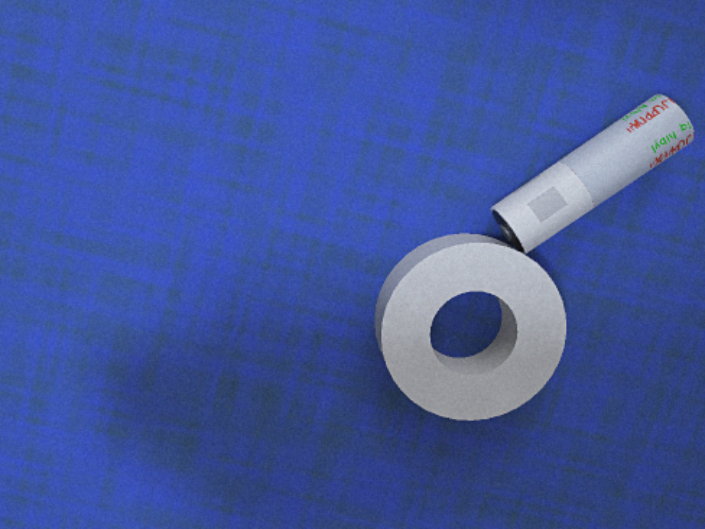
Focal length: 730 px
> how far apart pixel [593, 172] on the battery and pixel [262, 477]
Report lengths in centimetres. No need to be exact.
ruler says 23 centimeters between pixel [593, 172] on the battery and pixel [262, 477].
23
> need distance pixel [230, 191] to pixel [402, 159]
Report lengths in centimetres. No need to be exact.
9
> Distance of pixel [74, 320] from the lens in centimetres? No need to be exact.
37
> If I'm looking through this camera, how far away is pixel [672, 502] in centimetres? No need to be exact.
42
